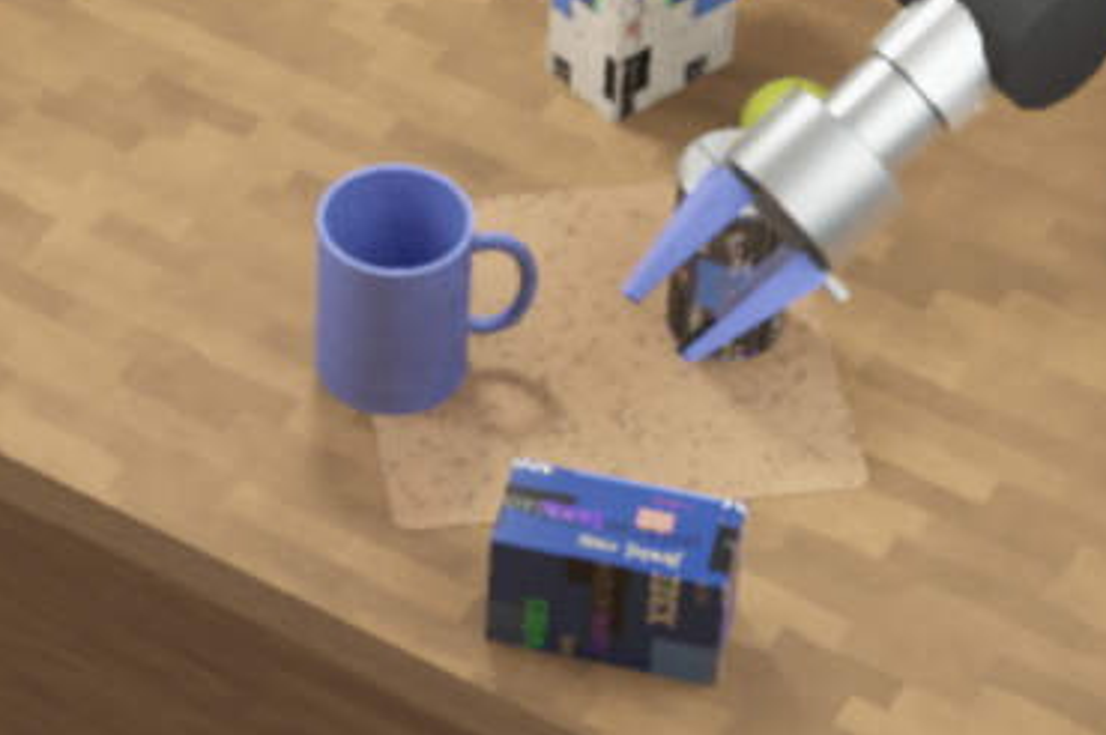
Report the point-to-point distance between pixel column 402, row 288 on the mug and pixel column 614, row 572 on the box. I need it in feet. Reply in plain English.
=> I get 0.7 ft.
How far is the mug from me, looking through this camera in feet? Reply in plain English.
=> Looks like 7.8 ft.
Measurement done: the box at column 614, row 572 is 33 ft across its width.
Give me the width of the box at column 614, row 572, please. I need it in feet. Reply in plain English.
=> I think there's been a mix-up: it looks like 0.4 ft, not 33 ft.
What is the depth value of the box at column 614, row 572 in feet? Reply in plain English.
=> Estimated at 7.5 ft.
